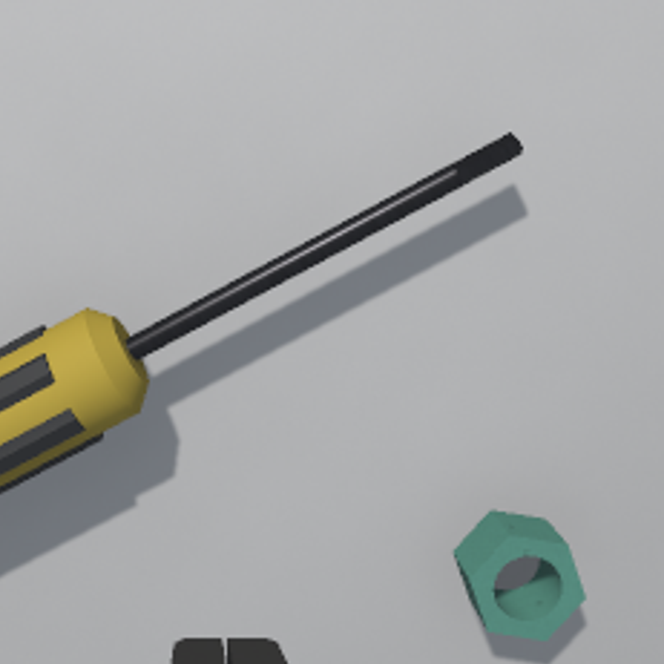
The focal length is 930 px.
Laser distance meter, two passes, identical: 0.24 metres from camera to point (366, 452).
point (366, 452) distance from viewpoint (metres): 0.24
